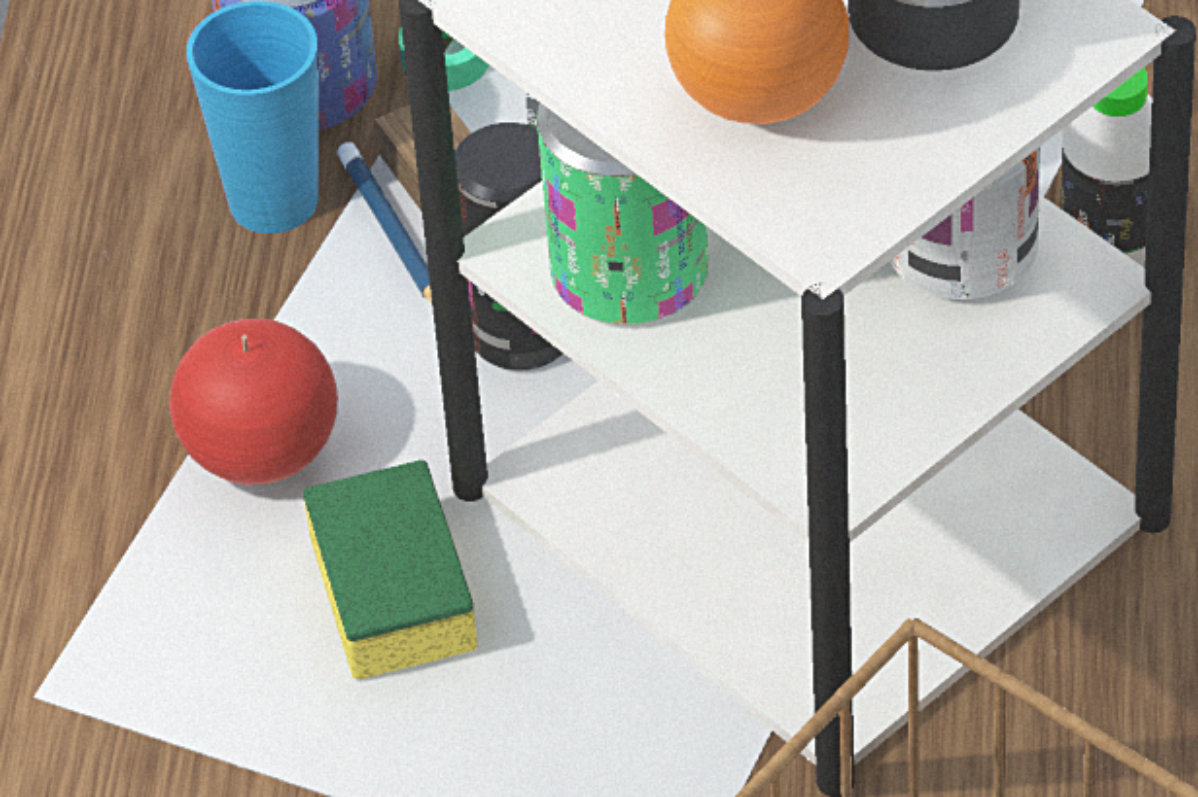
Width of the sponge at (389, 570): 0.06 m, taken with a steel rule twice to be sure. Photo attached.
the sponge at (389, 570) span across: 0.06 m
